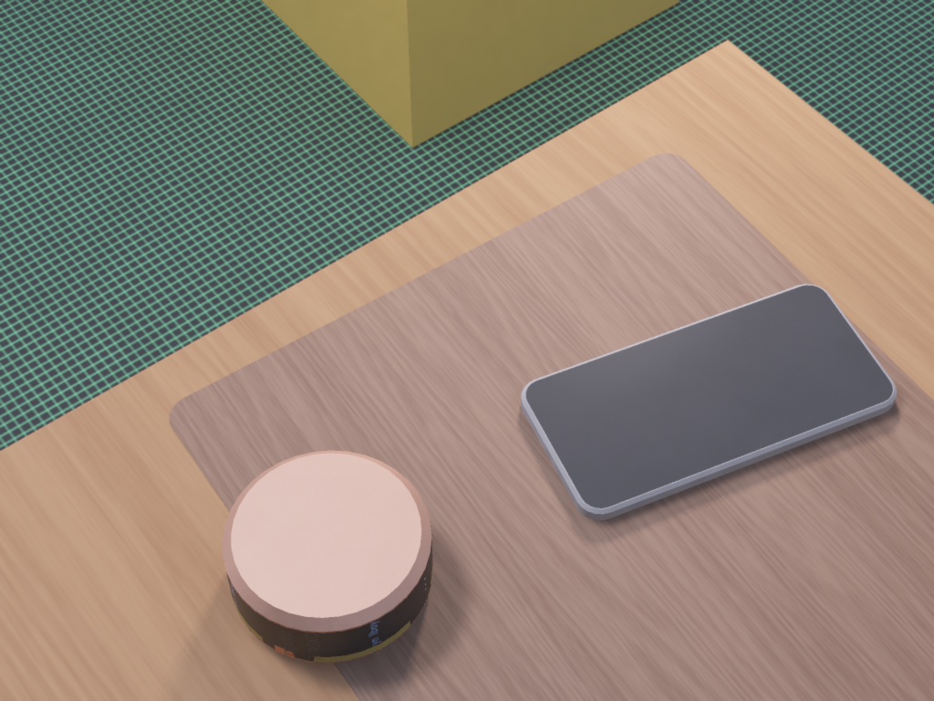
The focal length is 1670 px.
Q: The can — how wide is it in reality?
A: 8.3 cm
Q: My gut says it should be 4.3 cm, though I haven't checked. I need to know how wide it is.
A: 8.3 cm
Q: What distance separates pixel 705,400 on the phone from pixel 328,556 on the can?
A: 19 cm
